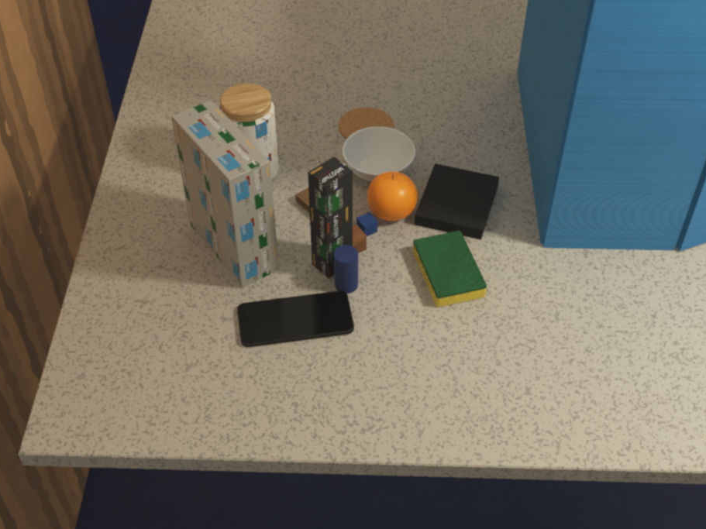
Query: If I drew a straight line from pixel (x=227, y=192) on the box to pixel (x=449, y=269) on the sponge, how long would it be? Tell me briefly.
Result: Just about 0.34m.
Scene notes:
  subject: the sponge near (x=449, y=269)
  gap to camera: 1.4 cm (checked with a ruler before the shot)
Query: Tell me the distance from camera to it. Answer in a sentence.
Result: That 1.4 cm doesn't fit this picture. I'd estimate 1.41m.
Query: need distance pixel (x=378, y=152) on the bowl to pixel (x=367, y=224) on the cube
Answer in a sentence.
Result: It's about 0.18m.
